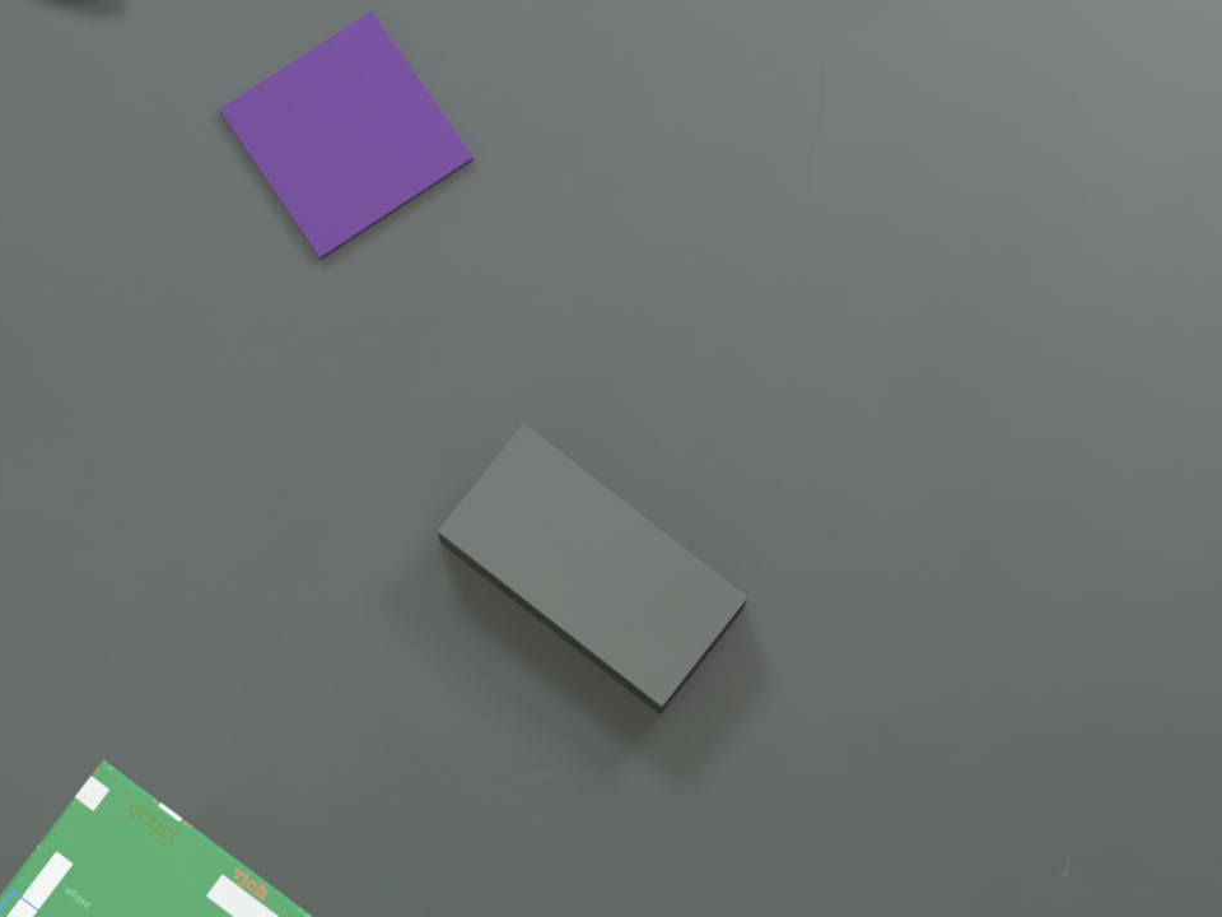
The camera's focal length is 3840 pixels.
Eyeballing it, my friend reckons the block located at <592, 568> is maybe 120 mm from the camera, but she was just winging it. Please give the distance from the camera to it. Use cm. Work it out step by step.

True size ~ 7.3 cm
Endpoints: (478, 480), (704, 656)
Apparent size = sqrt((704 - 478)**2 + (656 - 480)**2) = 286 px
Distance from the camera = focal length * true size / apparent size = 3840 * 7.3 / 286 = 98.0 cm
